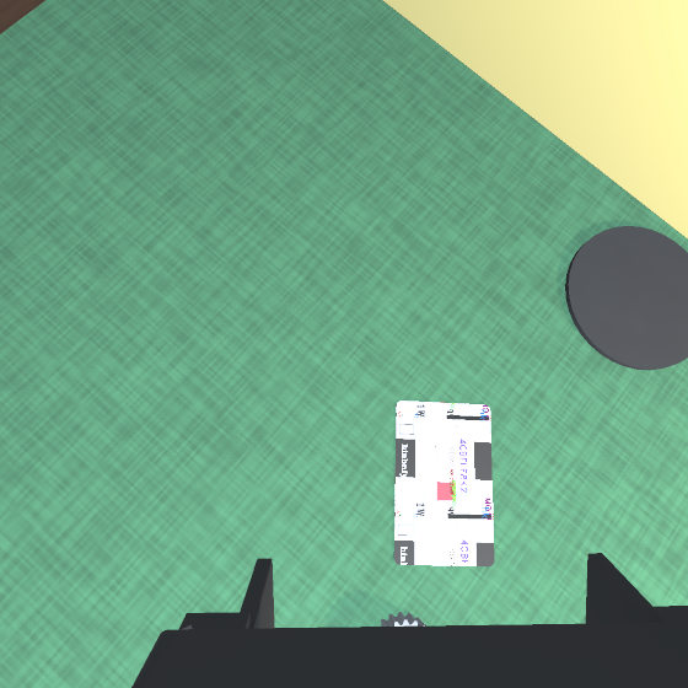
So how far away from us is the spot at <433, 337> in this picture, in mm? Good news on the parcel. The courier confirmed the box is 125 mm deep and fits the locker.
308

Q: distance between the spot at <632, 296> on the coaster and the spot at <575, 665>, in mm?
289

